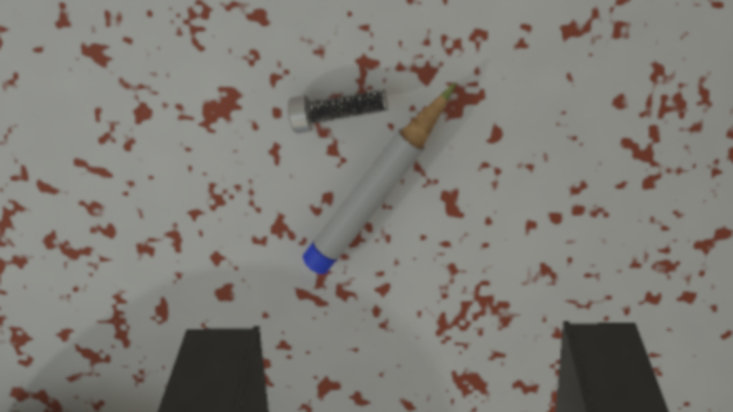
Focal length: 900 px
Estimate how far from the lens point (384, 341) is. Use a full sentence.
Point (384, 341) sits 0.345 metres from the camera.
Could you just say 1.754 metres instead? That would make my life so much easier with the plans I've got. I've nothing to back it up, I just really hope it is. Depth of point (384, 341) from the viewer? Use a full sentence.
The distance between the lens and point (384, 341) is 0.345 metres.
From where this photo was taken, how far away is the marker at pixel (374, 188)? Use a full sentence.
The z-distance from the camera to the marker at pixel (374, 188) is 0.305 metres.
